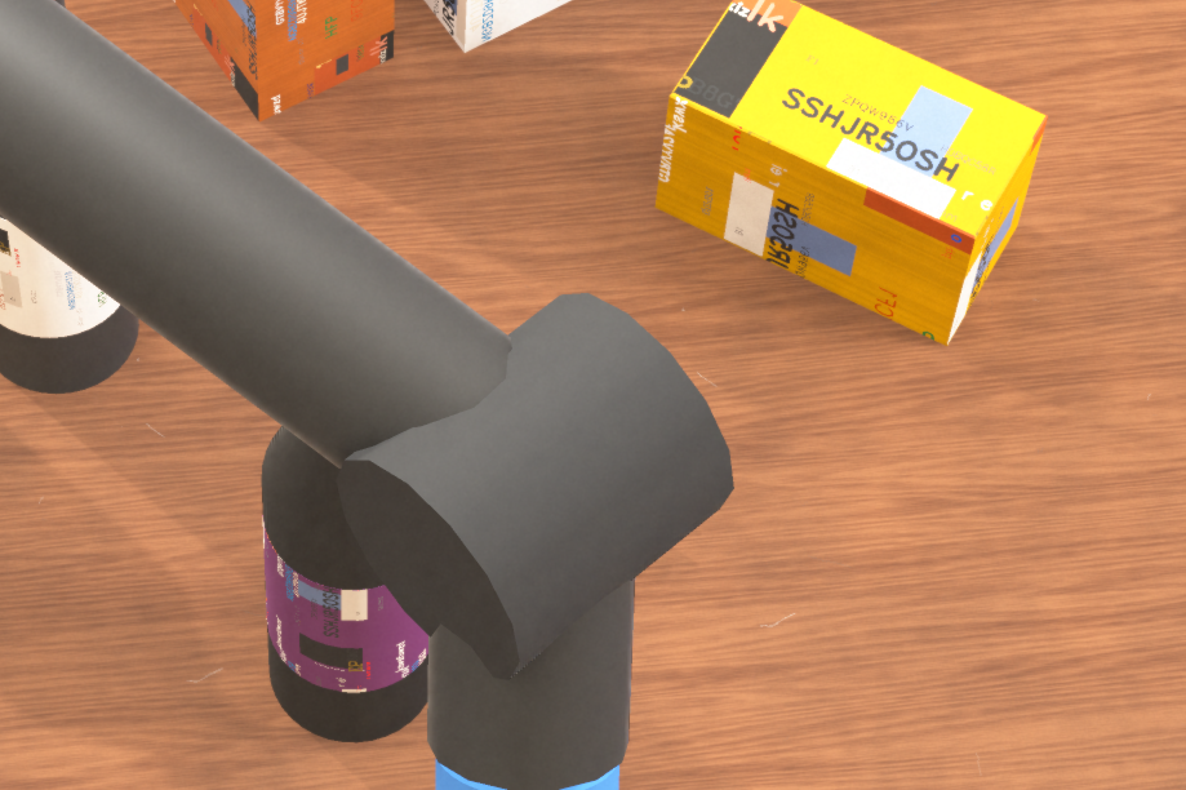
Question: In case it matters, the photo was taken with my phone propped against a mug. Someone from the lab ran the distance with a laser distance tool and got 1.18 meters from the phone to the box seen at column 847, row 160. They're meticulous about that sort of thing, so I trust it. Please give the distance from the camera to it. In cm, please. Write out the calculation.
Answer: Depth ≈ 118.0 cm (your figure)
So the depth is 118.0 cm.
